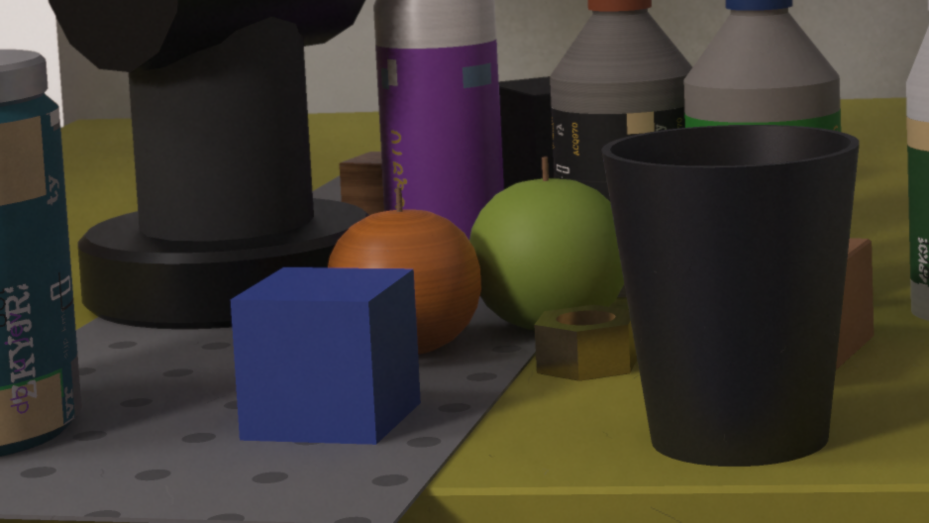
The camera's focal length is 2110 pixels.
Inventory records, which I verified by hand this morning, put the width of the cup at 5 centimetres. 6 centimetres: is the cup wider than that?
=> nope
